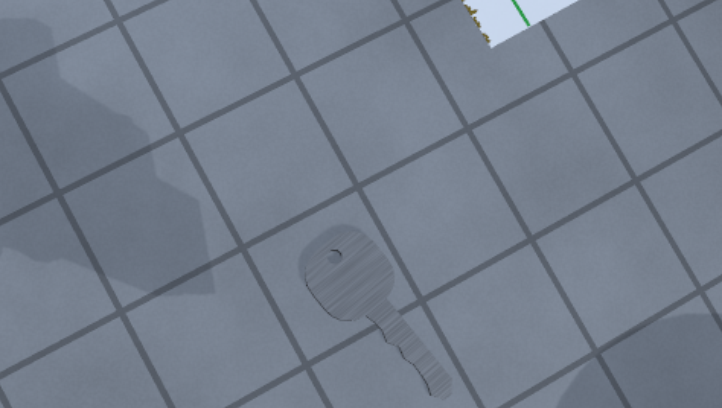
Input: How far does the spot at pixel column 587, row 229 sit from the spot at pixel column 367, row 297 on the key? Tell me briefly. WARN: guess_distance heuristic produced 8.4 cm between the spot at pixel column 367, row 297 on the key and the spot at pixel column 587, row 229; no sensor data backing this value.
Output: roughly 6.6 cm
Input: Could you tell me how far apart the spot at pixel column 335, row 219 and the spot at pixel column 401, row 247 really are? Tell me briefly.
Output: Looks like 1.9 cm.
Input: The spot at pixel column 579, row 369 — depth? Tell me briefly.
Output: Somewhere near 21.3 cm.
